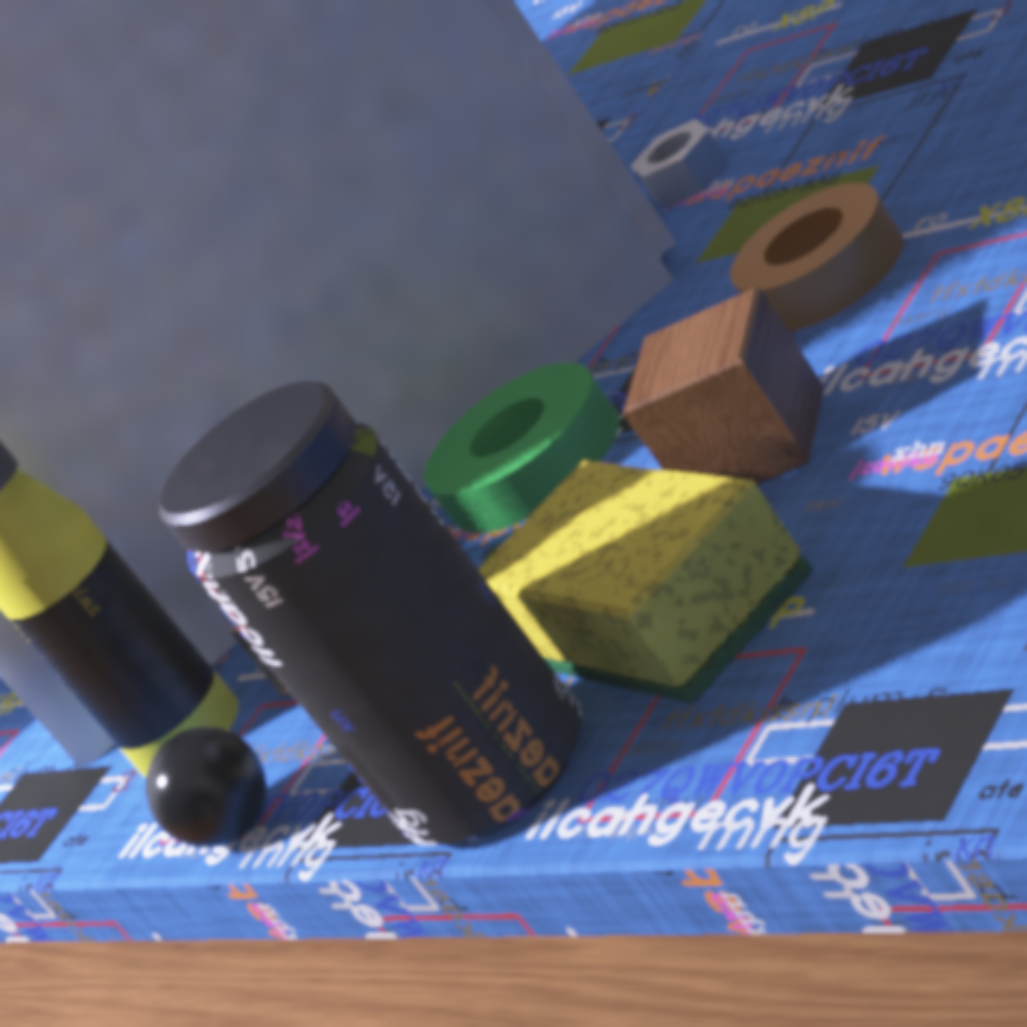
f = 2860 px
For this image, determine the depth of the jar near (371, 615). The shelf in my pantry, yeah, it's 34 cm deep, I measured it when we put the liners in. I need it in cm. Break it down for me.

Real size ~ 6.4 cm
Edges: (284, 683), (462, 550)
Size in the image = sqrt((462 - 284)**2 + (683 - 550)**2) = 222 px
Depth = focal length * real size / size in the image = 2860 * 6.4 / 222 = 82.5 cm
